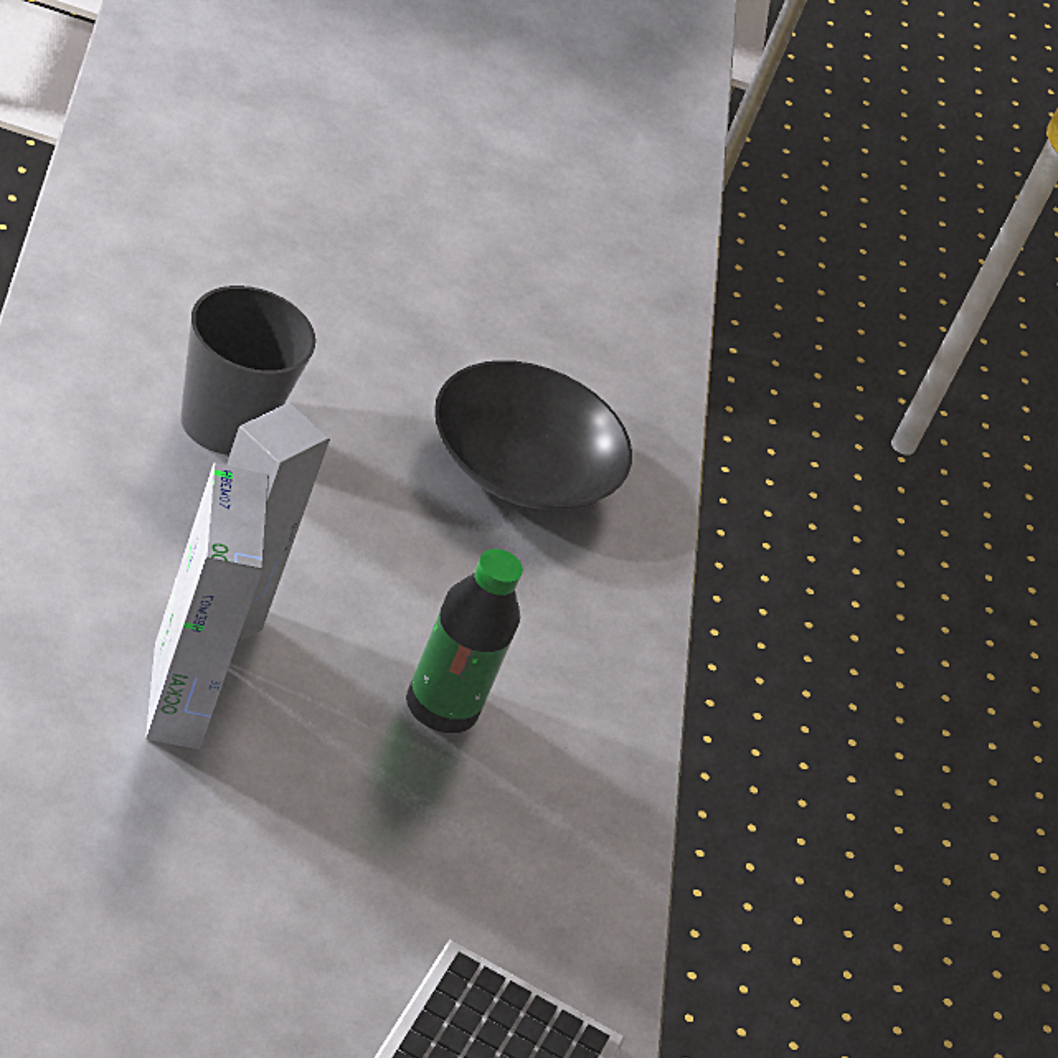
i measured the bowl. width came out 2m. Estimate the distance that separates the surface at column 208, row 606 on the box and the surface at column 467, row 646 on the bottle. 0.2m
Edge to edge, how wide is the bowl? It looks closer to 0.15m, so I'd double-check that 2m.
